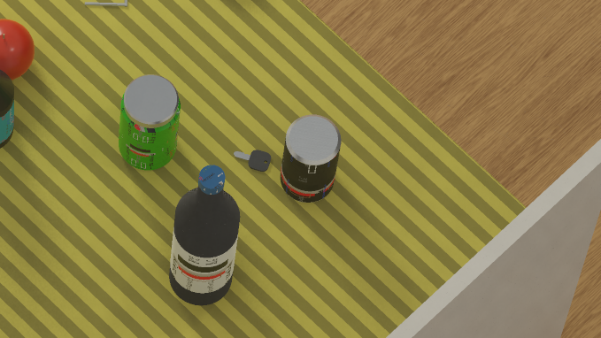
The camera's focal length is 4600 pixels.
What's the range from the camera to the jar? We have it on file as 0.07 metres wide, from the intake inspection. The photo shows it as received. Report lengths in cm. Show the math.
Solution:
True size = 7.0 cm (given)
Opposite edges: (119, 120), (178, 124)
Size in the image = √((178 − 119)² + (124 − 120)²) = 59 px
Distance from the camera = focal length × true size / size in the image = 4600 × 7.0 / 59 = 545.8 cm
